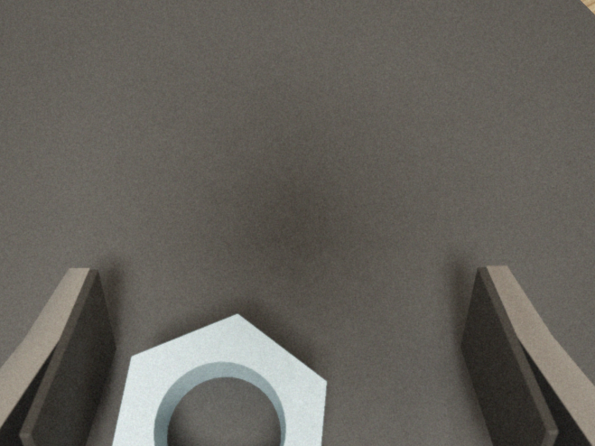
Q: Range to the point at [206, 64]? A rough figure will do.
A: Approximately 17 centimeters.
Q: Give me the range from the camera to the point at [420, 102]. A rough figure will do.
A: Approximately 17 centimeters.
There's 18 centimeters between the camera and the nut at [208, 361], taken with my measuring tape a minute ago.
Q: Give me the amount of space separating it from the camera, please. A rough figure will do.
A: 18 centimeters.
